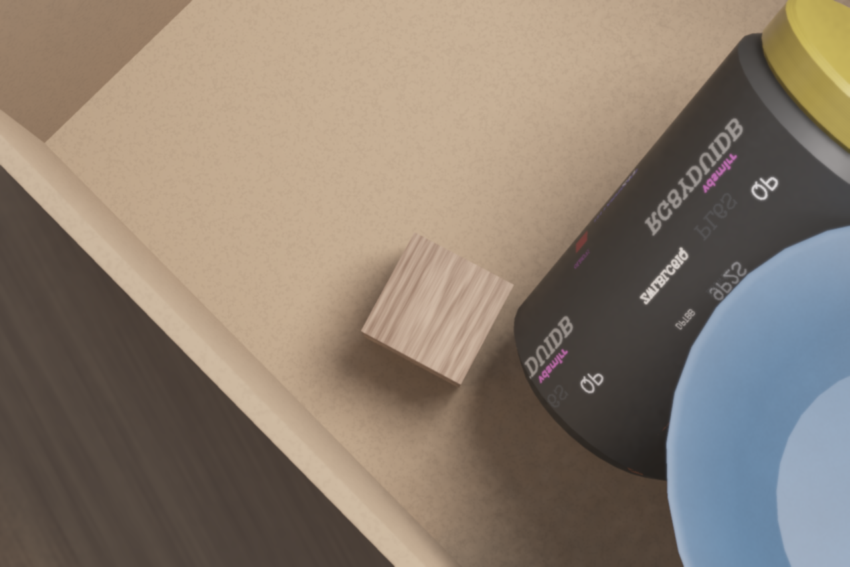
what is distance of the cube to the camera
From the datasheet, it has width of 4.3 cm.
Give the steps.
Physical size ≈ 4.3 cm (from the question)
Edge pixels: (387, 283), (486, 336)
Size in the image = √((486 - 387)² + (336 - 283)²) = 112 px
Focal length ≈ 1760 px
Depth = focal length · physical size / size in the image = 1760 · 4.3 / 112 = 67.6 cm
